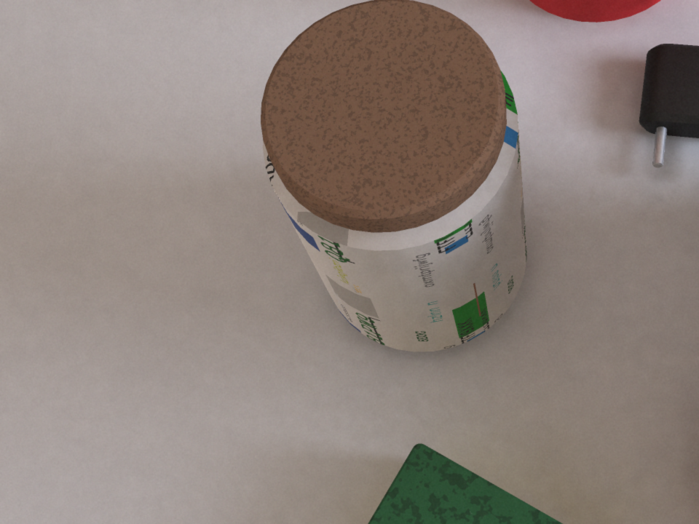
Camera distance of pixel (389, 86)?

15.3 inches.

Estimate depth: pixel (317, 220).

15.6 inches.

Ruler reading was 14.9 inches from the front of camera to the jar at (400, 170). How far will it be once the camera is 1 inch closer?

13.9 inches.

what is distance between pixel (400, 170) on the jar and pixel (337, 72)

1.6 inches.

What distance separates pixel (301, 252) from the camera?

20.8 inches.

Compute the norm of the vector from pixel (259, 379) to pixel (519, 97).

6.6 inches.

